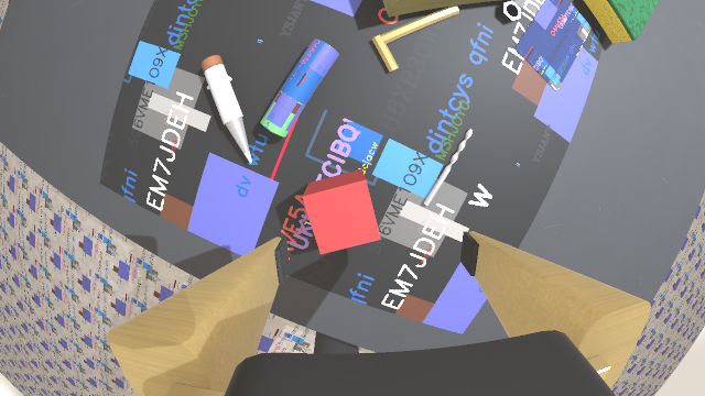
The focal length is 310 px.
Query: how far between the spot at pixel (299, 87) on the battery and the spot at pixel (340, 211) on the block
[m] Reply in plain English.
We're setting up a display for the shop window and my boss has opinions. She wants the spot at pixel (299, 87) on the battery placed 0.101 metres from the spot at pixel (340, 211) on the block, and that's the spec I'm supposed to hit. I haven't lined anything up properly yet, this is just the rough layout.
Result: Around 0.086 metres.
